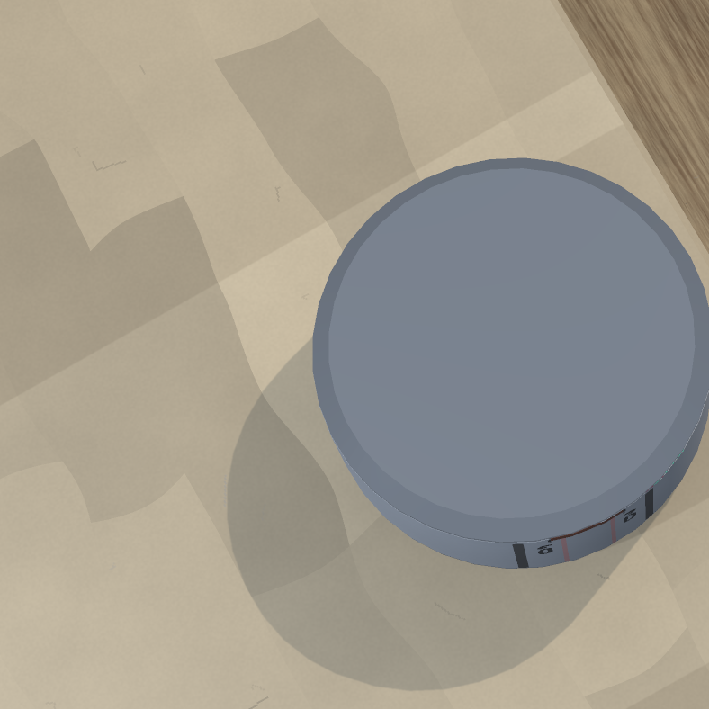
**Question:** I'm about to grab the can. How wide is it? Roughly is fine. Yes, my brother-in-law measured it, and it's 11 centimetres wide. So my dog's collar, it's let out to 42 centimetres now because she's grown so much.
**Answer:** 11 centimetres

